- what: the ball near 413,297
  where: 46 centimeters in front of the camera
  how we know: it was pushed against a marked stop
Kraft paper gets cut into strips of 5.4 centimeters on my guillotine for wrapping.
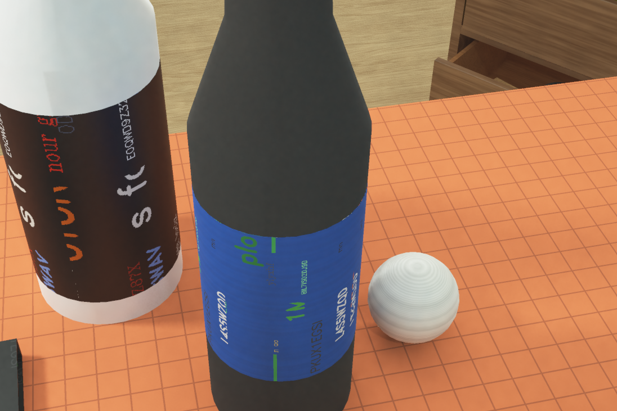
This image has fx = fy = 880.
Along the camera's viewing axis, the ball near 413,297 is 46 centimeters out.
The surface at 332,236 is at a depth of 36 centimeters.
